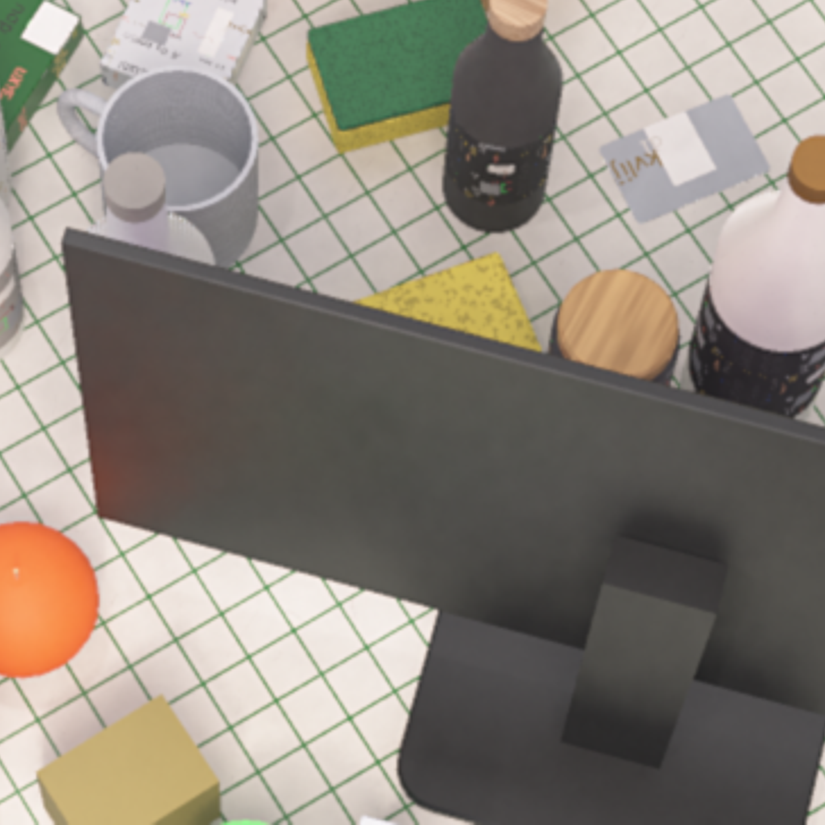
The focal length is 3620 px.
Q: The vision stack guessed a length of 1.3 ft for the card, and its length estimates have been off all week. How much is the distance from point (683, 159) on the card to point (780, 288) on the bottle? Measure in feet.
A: approx. 0.9 ft
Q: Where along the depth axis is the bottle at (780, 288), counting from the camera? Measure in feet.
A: approx. 6 ft
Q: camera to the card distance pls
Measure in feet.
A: approx. 6.9 ft
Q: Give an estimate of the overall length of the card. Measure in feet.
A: approx. 0.3 ft
